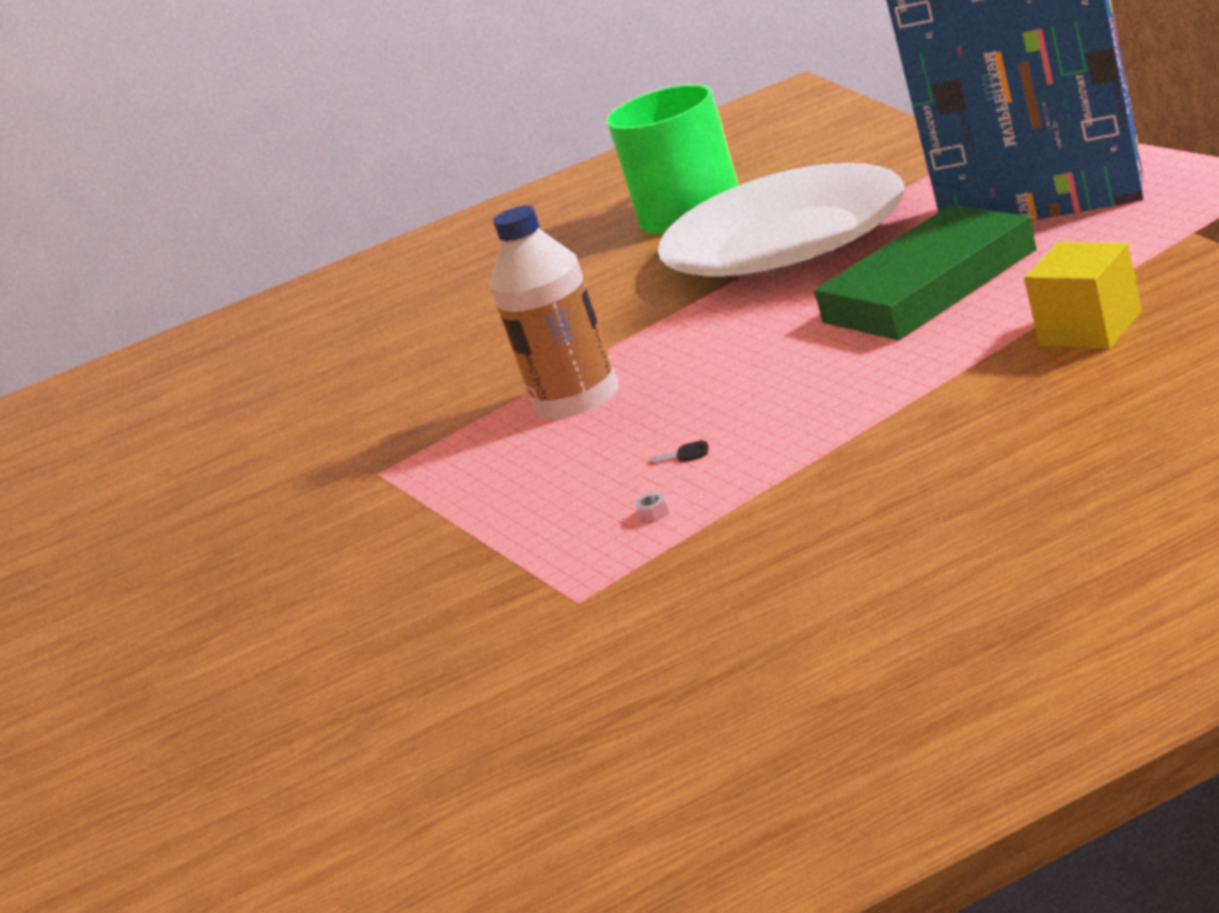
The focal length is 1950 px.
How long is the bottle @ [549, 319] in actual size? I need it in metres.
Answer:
0.15 metres
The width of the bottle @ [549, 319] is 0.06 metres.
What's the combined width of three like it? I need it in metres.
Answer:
0.18 metres
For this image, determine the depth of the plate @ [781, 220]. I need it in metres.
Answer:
1.55 metres
